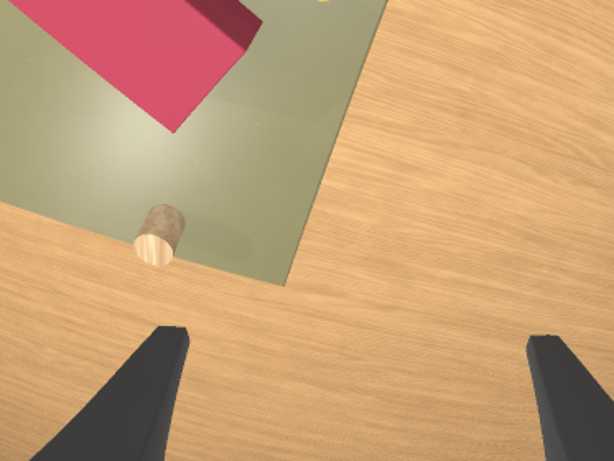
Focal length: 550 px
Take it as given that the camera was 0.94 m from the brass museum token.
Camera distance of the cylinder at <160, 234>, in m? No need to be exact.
0.42 m

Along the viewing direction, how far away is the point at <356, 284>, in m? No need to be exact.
1.44 m

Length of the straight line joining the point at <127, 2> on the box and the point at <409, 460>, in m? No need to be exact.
2.18 m

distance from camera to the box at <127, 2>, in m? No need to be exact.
0.28 m

